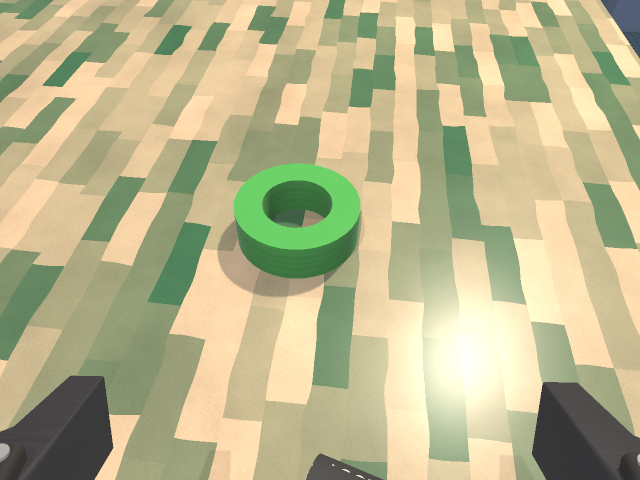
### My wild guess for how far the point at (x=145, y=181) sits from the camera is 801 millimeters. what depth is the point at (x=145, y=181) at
268 millimeters

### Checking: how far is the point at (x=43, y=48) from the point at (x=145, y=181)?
185 millimeters

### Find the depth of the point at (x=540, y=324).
209 millimeters

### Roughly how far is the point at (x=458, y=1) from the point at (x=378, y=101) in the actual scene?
182 millimeters

